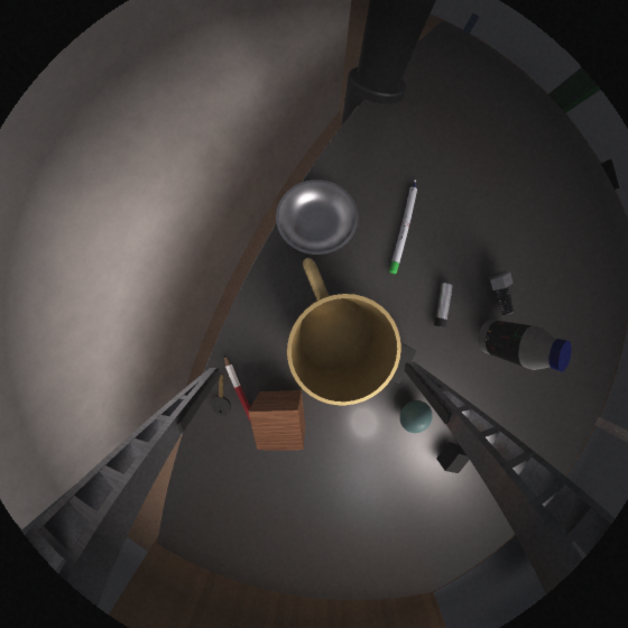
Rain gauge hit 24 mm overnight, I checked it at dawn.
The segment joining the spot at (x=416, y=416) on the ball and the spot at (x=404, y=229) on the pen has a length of 206 mm.
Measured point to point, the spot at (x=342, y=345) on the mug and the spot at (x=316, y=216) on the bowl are 142 mm apart.
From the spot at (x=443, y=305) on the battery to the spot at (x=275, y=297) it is 187 mm.
